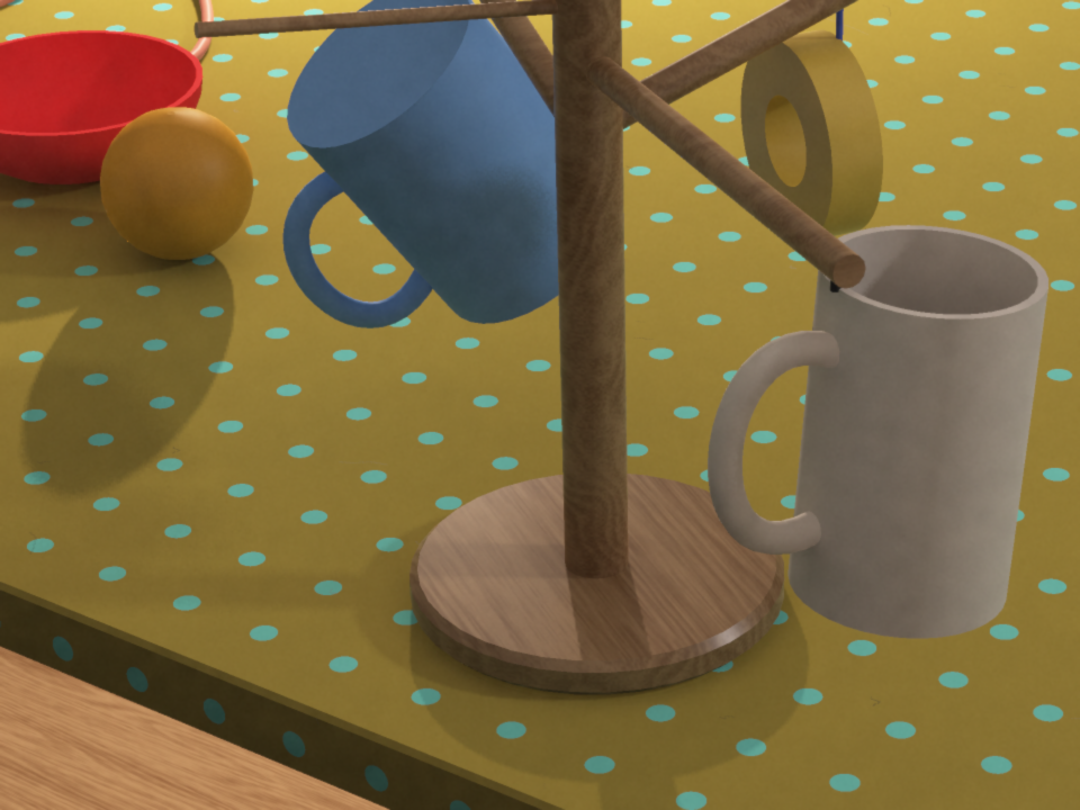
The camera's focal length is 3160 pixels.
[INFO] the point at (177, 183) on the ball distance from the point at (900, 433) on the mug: 0.531 m
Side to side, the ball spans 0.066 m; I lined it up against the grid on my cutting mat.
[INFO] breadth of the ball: 0.066 m
